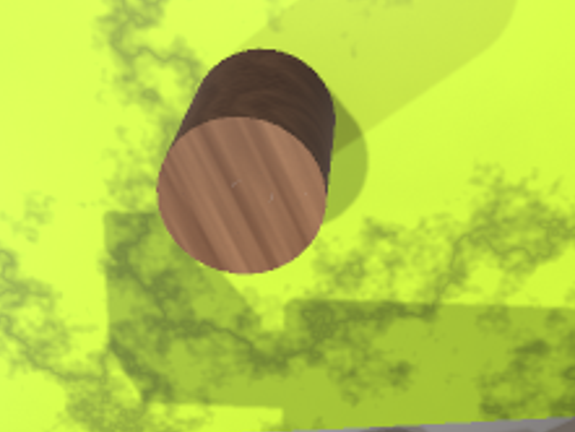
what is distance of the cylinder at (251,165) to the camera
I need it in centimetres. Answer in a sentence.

The cylinder at (251,165) sits about 25.6 cm away.

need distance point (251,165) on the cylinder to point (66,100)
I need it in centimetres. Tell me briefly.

Close to 7.9 cm.

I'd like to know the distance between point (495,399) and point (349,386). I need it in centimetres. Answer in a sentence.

It comes to 4.4 cm.

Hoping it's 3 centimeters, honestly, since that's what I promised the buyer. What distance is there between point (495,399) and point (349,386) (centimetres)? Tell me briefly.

Around 4.4 cm, point to point.

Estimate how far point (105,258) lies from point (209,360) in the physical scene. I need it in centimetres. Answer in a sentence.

It comes to 4.4 cm.

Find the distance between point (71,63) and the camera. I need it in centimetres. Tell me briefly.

About 30.8 cm.

